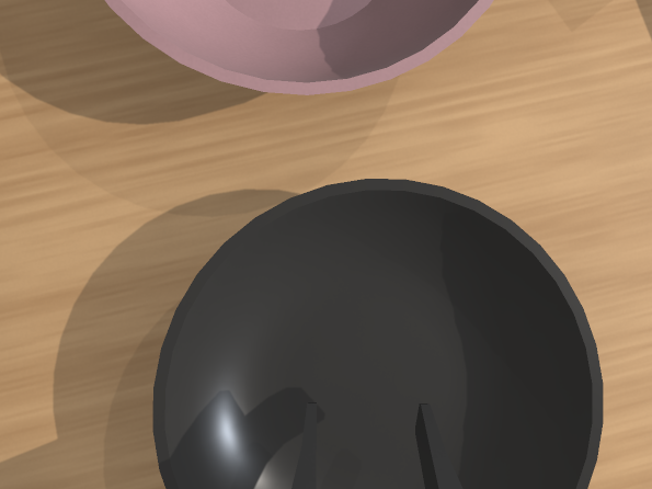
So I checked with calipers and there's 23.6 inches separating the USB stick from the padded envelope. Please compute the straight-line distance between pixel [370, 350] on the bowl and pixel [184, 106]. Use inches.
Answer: 3.6 inches.
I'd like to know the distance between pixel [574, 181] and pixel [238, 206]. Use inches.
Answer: 4.2 inches.
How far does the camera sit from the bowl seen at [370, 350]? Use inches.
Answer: 6.1 inches.
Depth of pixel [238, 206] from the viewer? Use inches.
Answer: 6.1 inches.
